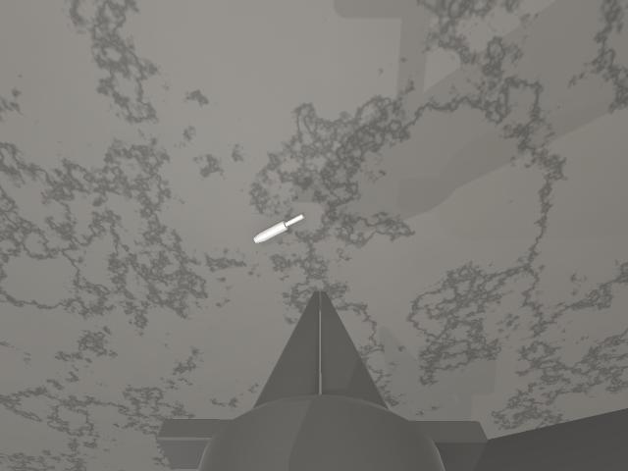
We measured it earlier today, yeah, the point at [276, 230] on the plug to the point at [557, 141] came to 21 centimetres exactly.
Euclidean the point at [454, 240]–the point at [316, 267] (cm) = 11.7
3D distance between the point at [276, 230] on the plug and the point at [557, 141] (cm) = 21
